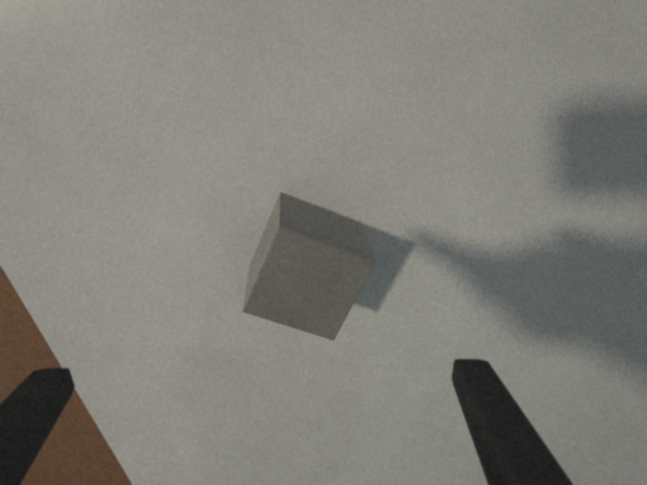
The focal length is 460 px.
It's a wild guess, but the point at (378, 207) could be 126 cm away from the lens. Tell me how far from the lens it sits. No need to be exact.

~25 cm

